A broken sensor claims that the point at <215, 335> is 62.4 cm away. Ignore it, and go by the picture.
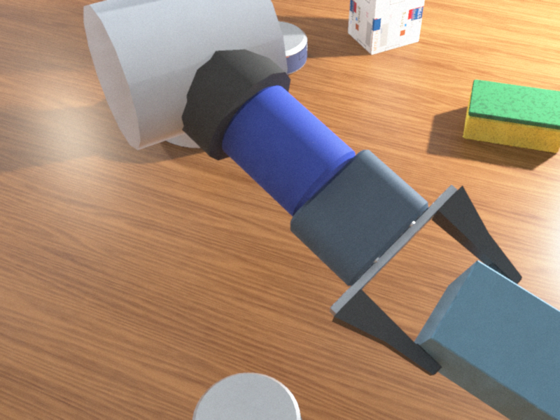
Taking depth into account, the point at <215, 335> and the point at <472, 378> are 23 cm apart.
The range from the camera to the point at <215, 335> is 56.2 cm.
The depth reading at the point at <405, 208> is 43.5 cm.
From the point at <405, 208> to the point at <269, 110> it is 11.2 cm.
